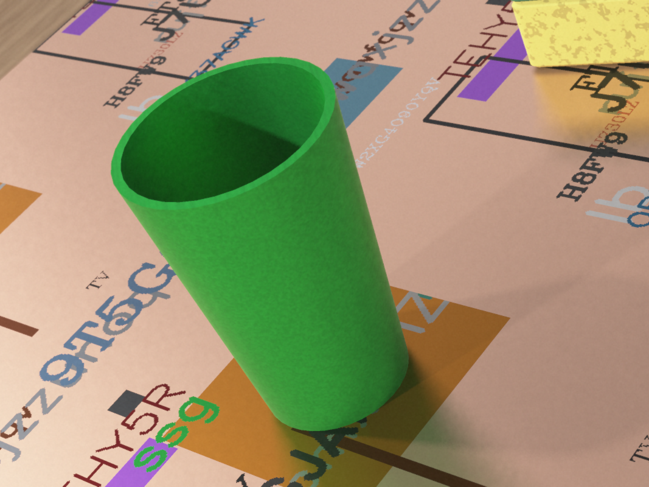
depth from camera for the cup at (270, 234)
Its depth is about 0.445 m.

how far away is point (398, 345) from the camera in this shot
Maybe 0.5 m.

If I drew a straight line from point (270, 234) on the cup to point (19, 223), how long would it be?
About 0.228 m.

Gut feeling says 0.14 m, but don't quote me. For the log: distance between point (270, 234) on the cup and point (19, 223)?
~0.228 m

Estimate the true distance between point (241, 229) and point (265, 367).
I get 0.059 m.

